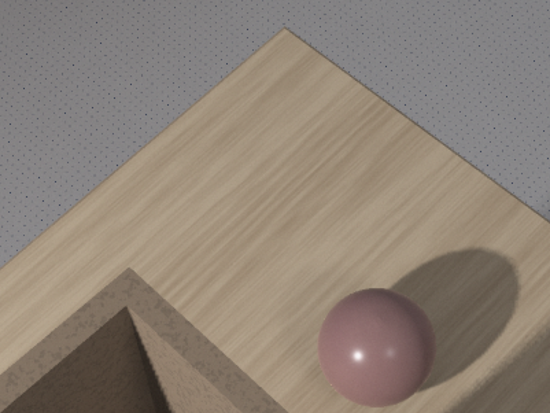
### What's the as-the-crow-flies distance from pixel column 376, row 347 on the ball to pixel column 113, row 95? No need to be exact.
Around 45 in, point to point.

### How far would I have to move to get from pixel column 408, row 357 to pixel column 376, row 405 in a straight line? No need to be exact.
I get 1 in.

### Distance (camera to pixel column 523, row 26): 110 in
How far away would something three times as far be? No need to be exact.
It works out to 330 in.

